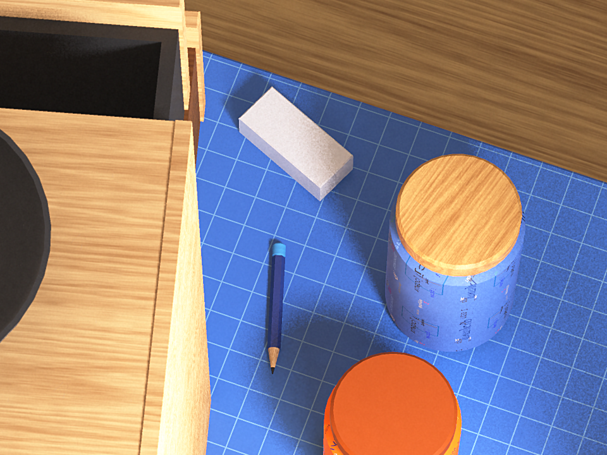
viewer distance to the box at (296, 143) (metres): 2.1
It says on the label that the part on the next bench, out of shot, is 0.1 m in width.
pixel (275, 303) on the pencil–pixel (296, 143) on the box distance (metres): 0.1
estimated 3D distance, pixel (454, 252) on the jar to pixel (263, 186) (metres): 0.2
